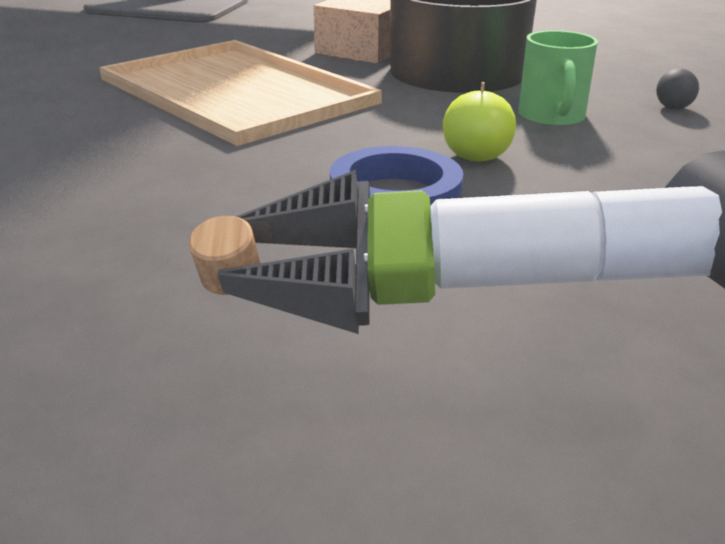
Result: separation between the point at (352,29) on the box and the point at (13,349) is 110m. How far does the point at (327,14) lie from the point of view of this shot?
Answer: approximately 0.978m
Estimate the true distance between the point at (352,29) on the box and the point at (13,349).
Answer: That 110m doesn't fit this picture. I'd estimate 0.649m.
